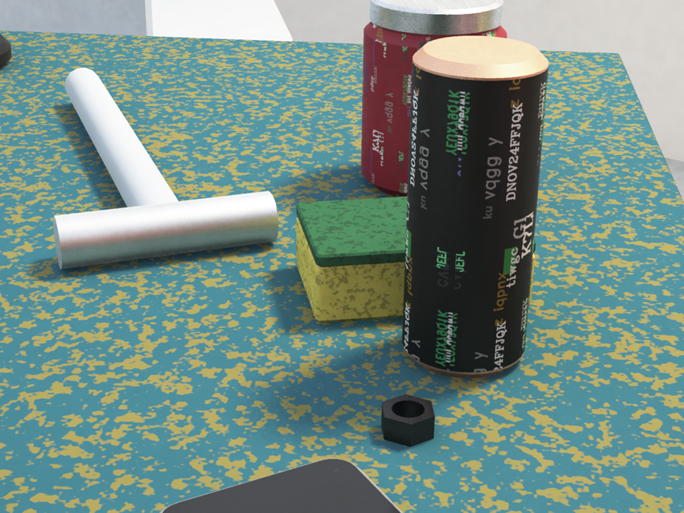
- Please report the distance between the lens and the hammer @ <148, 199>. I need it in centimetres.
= 62
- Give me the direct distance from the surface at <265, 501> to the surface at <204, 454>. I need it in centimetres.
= 4.9
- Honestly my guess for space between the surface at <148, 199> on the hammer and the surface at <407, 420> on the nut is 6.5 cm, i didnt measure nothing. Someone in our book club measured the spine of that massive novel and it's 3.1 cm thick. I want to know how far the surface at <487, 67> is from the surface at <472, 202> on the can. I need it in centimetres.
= 5.3
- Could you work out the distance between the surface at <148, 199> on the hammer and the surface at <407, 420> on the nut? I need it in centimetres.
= 22.7
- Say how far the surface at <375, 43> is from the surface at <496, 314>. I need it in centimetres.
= 23
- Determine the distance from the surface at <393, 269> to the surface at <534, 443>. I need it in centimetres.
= 11.7
